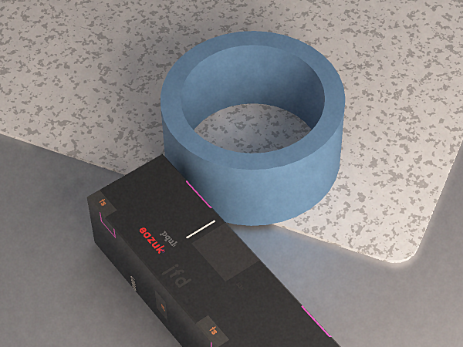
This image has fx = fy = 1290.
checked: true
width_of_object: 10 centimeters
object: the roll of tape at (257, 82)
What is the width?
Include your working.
Real size = 10.0 cm, as given
Answer: 10.0 cm
